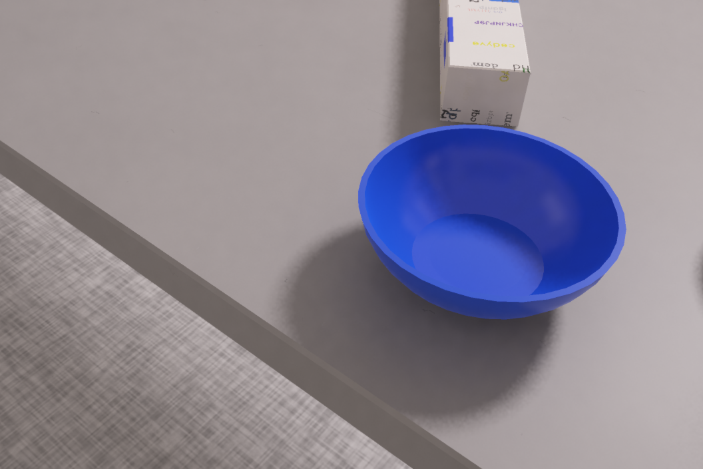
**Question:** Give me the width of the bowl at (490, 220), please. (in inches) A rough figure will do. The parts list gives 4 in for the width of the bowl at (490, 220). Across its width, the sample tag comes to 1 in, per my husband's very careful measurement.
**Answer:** 4 in.

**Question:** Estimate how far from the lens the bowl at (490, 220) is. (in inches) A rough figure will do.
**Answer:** 14 in.

